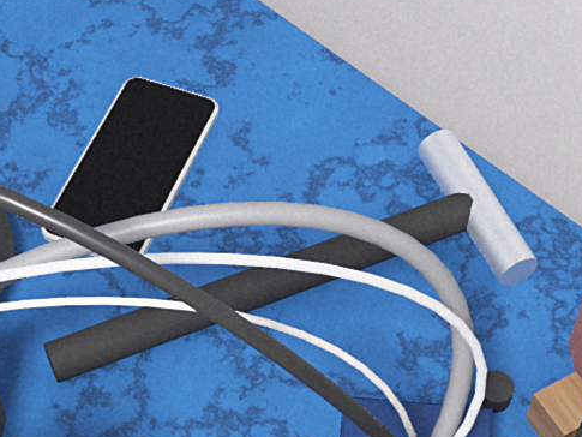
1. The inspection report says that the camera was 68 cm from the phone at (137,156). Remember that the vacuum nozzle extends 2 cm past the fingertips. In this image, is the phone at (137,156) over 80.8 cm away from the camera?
no
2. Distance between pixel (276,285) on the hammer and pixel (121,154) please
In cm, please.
about 11.3 cm
